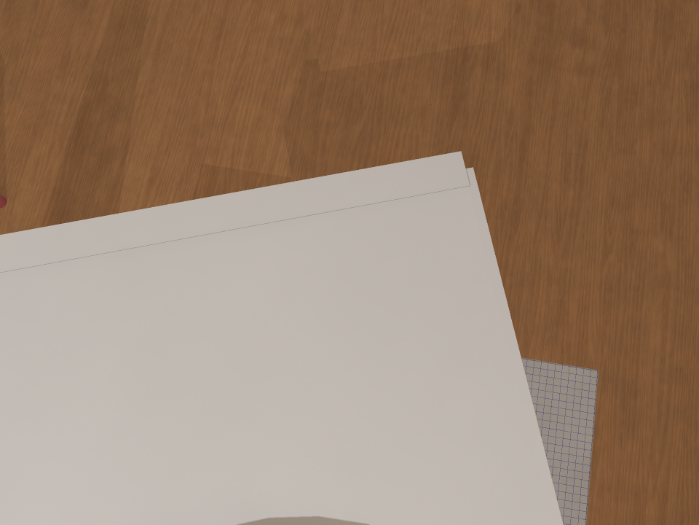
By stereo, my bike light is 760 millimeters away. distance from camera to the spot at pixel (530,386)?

801 millimeters

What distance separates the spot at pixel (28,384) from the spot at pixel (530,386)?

620 millimeters

